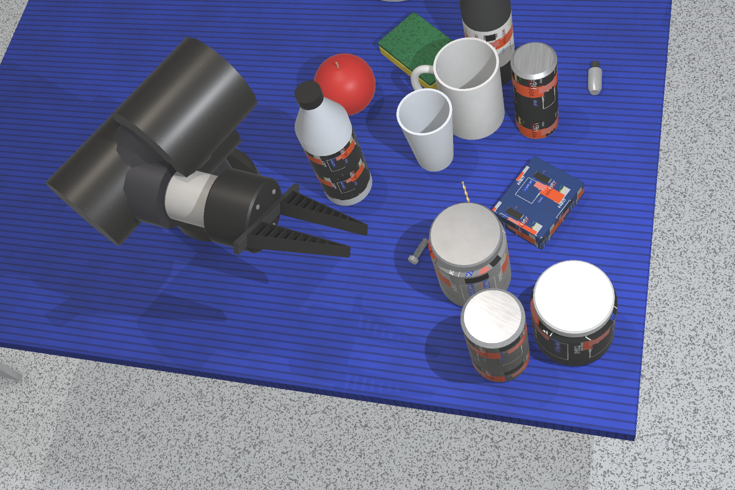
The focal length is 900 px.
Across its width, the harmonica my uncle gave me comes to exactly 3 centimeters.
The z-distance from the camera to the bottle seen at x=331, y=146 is 103.1 centimeters.
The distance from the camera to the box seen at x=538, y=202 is 106.9 centimeters.
